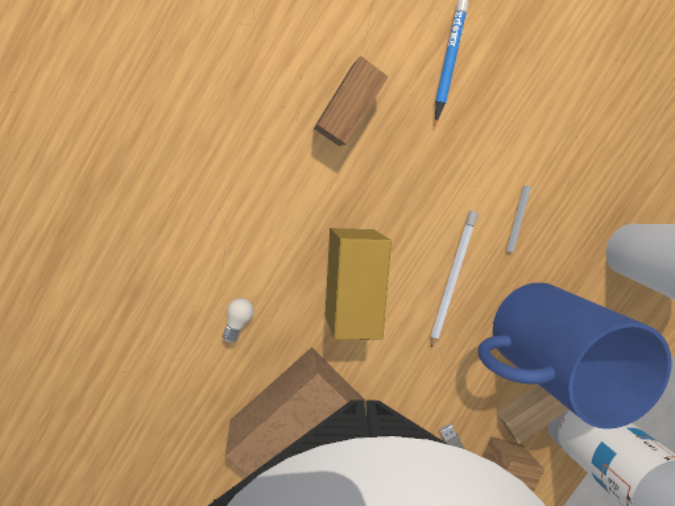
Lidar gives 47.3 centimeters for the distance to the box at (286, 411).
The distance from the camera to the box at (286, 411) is 47.3 centimeters.
